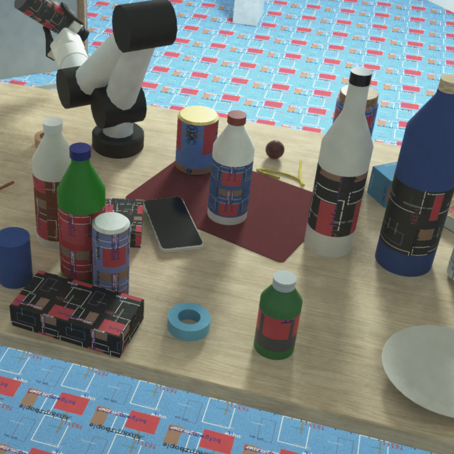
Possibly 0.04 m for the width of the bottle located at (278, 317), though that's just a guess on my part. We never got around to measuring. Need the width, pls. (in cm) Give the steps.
Distance from the camera ≈ 103.1 cm
Opposite edges: (258, 311), (299, 318)
Size in the image = √((299 − 258)² + (318 − 311)²) = 42 px
Focal length ≈ 790 px
Actual size = distance from the camera × size in the image ÷ focal length = 103.1 × 42 ÷ 790 = 5.5 cm
